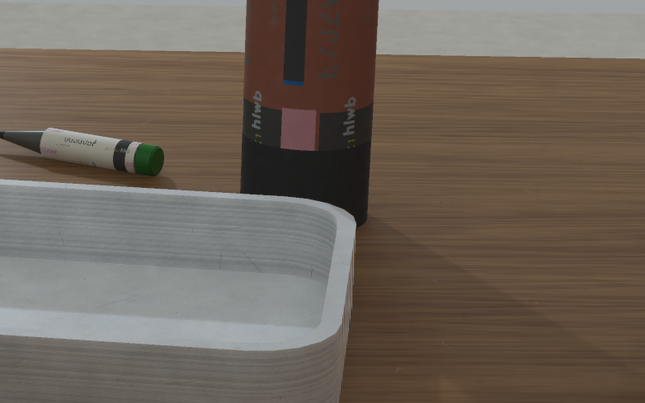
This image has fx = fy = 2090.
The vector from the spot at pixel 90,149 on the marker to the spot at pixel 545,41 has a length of 4.395 meters.
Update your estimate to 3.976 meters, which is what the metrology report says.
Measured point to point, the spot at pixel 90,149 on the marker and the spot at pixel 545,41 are 3.976 meters apart.
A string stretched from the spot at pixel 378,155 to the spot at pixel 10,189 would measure 0.23 meters.
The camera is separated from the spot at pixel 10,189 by 0.8 meters.
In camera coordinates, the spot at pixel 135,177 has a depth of 0.926 meters.
